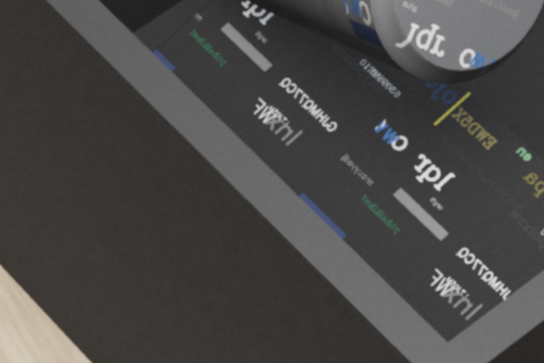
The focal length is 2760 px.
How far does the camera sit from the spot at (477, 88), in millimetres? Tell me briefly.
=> Roughly 1074 mm.
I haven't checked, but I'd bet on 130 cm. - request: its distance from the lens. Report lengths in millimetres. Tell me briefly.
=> Roughly 1074 mm from the viewpoint.
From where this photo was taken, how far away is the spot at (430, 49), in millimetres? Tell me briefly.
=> Roughly 876 mm.
